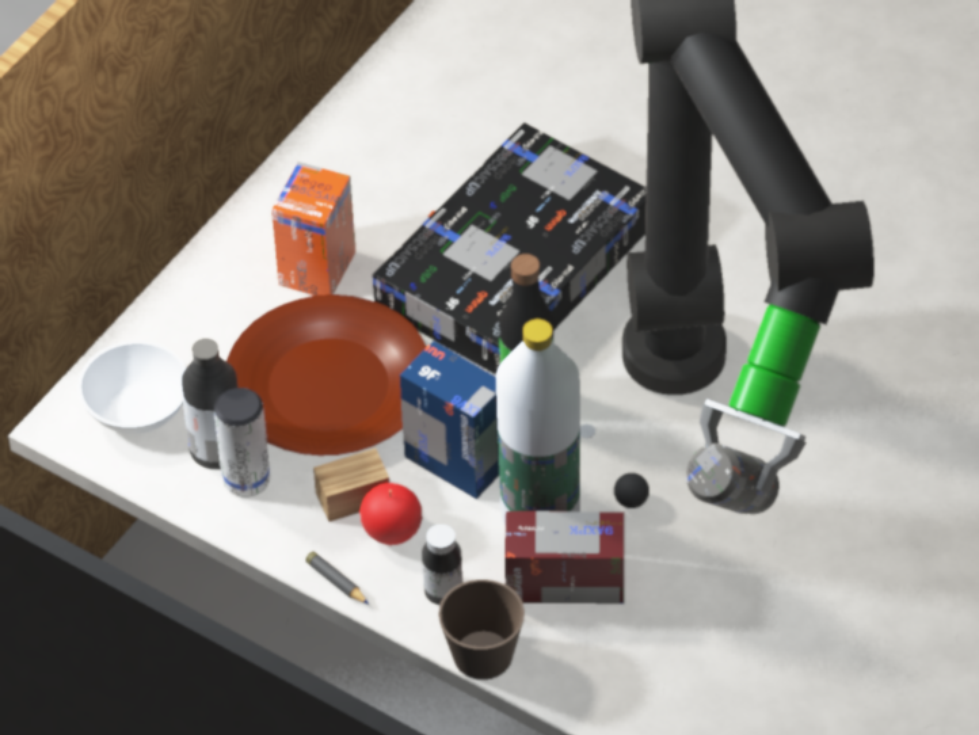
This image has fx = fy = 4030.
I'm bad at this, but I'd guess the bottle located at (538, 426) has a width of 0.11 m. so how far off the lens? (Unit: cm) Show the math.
Actual size ≈ 8.6 cm
Edge pixels: (498, 423), (579, 421)
Size in pixels = √((579 - 498)² + (423 - 421)²) = 81 px
Distance = focal length · actual size / size in pixels = 4030 · 8.6 / 81 = 427.9 cm
